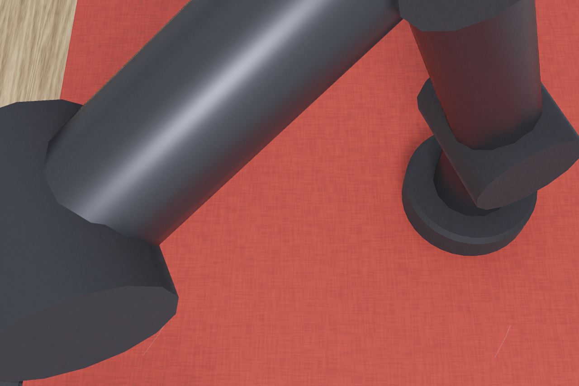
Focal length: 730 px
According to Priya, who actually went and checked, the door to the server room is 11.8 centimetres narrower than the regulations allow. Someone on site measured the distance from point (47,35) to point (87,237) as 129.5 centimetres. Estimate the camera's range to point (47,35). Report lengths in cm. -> 142.8
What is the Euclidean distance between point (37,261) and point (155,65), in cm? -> 7.4
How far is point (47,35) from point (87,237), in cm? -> 129.5
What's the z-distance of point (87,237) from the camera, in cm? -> 24.2
